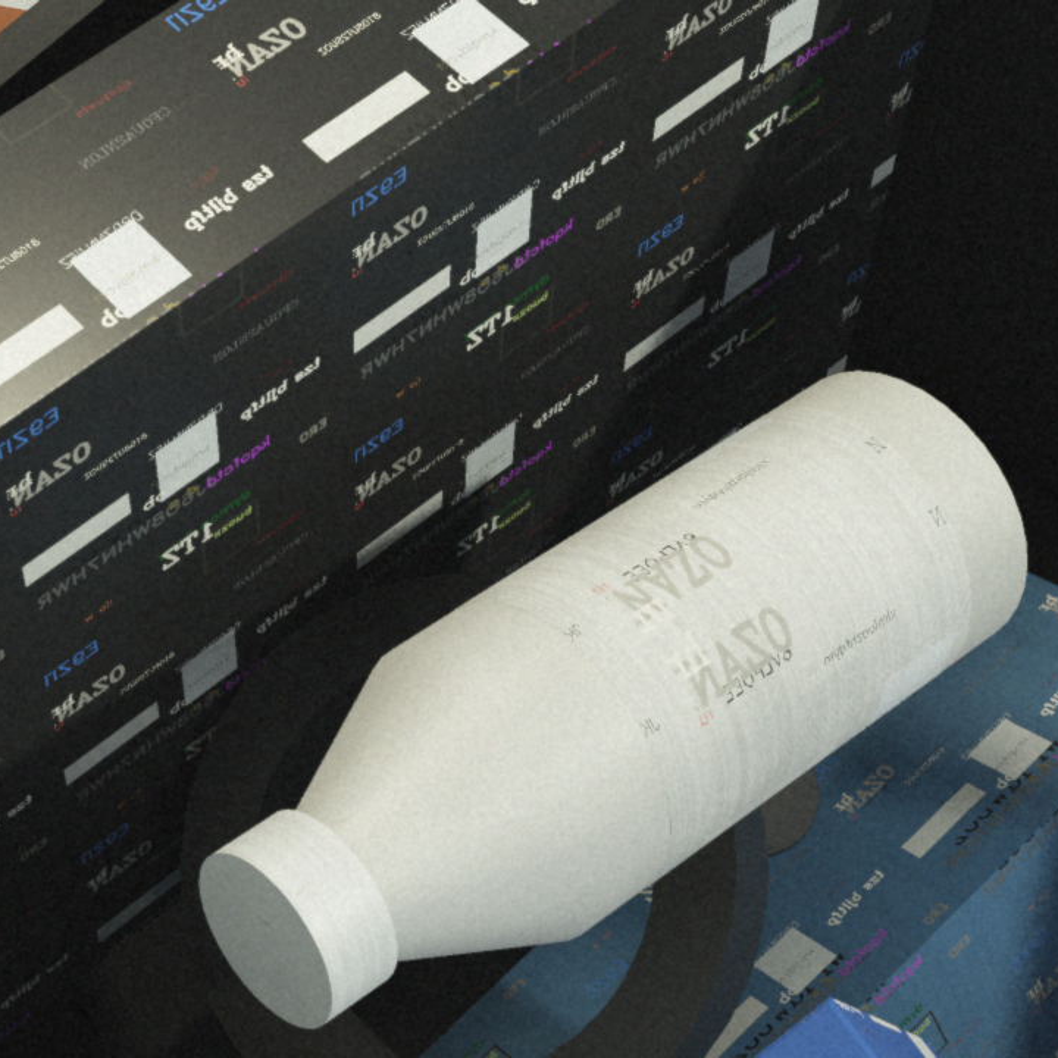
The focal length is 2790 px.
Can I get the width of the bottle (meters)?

0.052 m.

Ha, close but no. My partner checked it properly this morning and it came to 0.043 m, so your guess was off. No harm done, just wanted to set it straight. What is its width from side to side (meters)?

0.043 m.

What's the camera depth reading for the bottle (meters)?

0.351 m.

